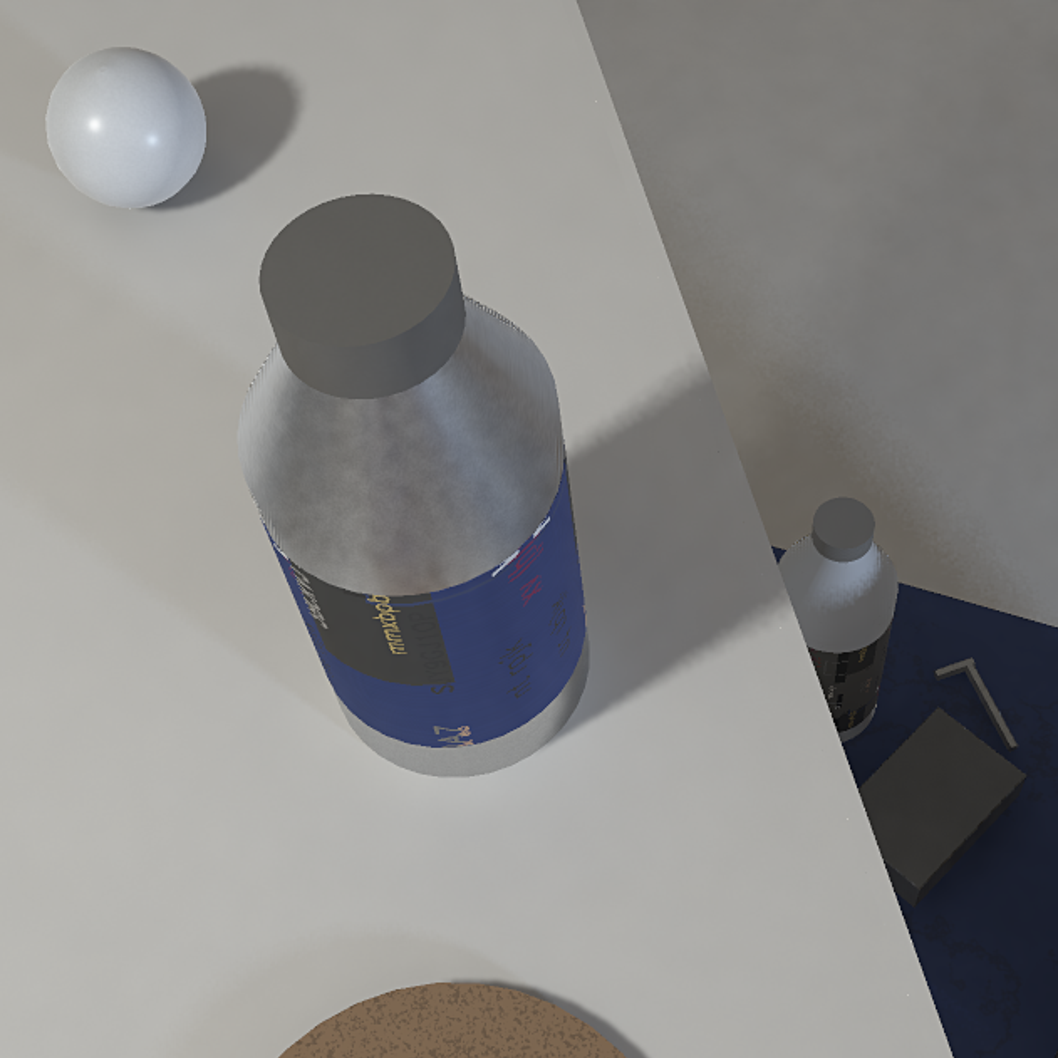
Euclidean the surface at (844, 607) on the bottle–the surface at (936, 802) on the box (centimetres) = 14.3
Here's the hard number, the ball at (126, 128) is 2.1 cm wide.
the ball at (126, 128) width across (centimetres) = 2.1
